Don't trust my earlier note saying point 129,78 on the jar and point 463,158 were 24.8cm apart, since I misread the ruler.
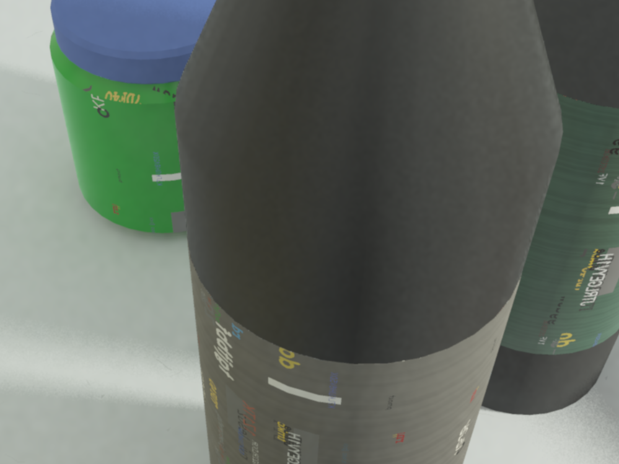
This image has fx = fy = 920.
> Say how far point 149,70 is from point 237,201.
19cm
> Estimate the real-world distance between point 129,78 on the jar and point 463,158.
21.4cm
